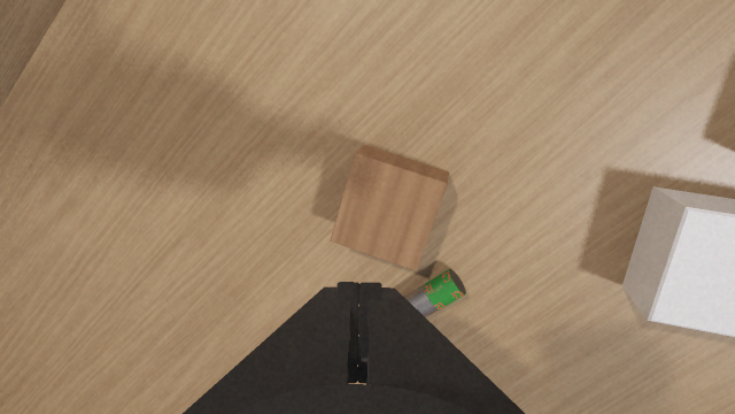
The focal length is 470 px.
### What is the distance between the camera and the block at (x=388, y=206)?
Its depth is about 202 millimetres.

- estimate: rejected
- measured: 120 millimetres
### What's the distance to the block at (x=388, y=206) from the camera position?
The camera is 120 millimetres from the block at (x=388, y=206).

